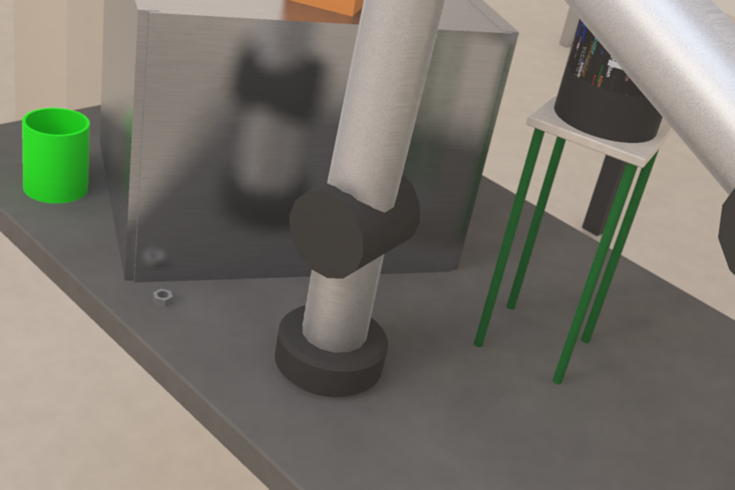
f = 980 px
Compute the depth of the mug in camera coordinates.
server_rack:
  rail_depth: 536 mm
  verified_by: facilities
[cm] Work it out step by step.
Actual span ≈ 10.1 cm
Edges: (55, 108), (55, 203)
Span in pixels = 203 - 108 = 95 px
Depth = focal length · actual span / span in pixels = 980 · 10.1 / 95 = 104.2 cm
